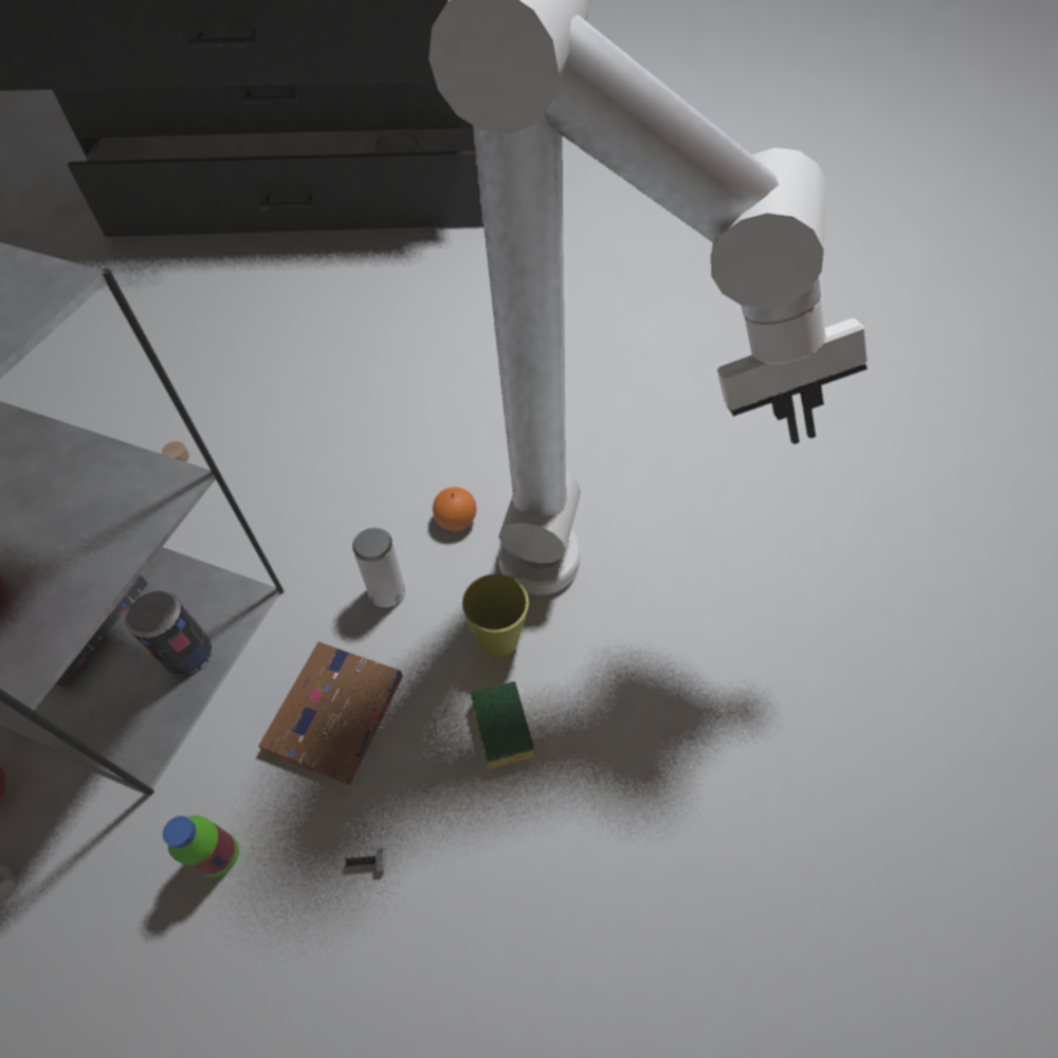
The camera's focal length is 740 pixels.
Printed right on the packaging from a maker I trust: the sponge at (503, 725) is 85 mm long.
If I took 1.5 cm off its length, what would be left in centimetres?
That comes to 7 cm.

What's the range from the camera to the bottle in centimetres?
69.7 cm.

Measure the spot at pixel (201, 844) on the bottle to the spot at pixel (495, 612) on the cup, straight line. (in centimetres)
I get 39.5 cm.

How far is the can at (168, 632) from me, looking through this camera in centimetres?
It's 80 cm away.

